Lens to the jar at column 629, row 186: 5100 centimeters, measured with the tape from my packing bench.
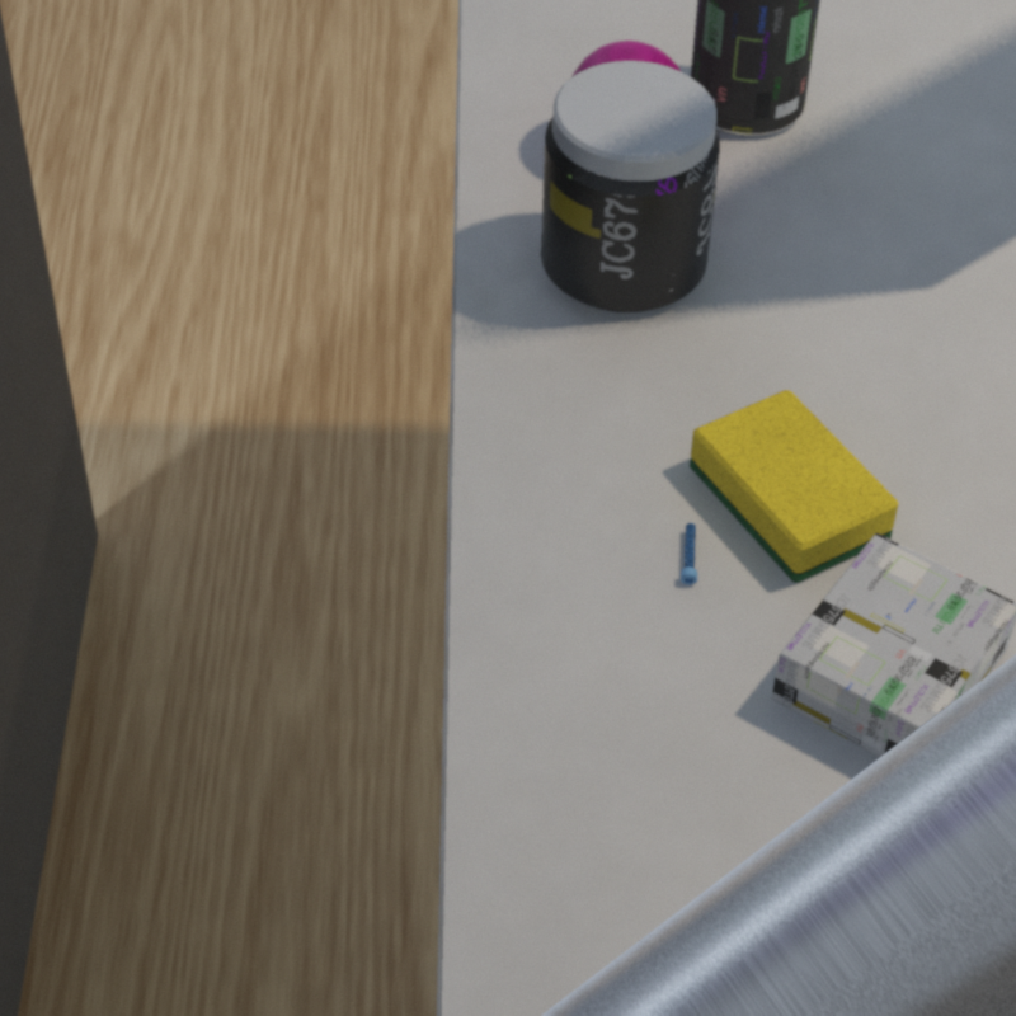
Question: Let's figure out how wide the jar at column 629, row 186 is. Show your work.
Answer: 5100 centimeters can't be right, so I'll go by the picture.
Depth ≈ 105.9 cm
Edge pixels: (544, 183), (715, 189)
Size in the image = √((715 − 544)² + (189 − 183)²) = 171 px
Focal length ≈ 2160 px
Actual size = depth × size in the image / focal length = 105.9 × 171 / 2160 = 8.4 cm
